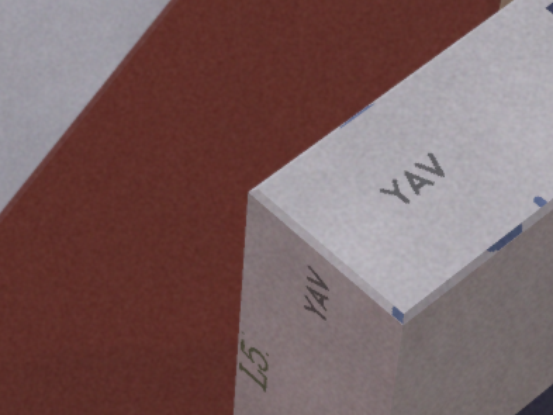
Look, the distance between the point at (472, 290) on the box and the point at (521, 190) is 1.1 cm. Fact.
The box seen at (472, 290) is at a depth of 27.1 cm.
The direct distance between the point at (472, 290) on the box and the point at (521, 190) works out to 1.1 cm.
